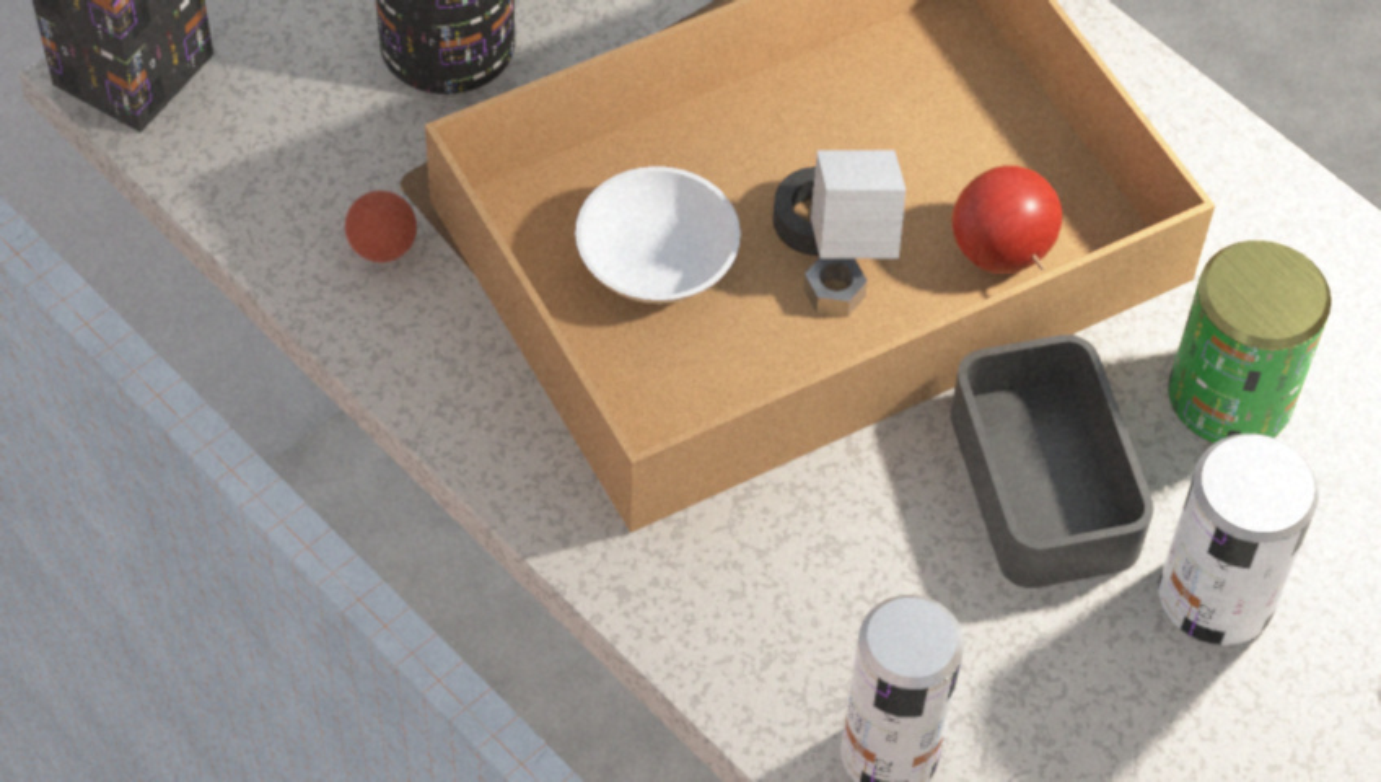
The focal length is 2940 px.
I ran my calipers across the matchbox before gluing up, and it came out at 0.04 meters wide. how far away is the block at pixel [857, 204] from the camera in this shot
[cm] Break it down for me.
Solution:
True size ≈ 5.2 cm
Endpoints: (813, 204), (903, 204)
Size in pixels = 903 − 813 = 90 px
Depth = focal length × true size / size in pixels = 2940 × 5.2 / 90 = 169.9 cm
